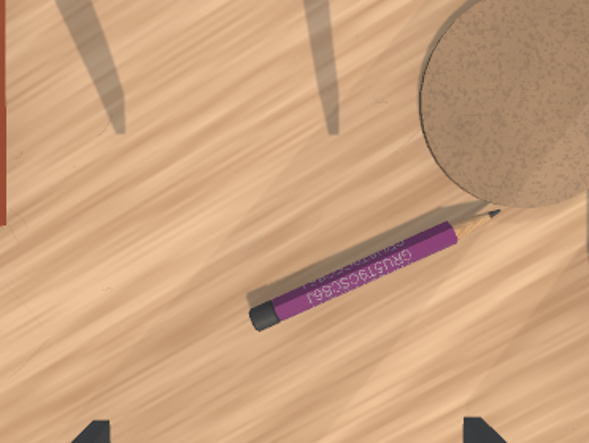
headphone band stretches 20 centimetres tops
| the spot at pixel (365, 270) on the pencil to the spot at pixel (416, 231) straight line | 3 centimetres. |
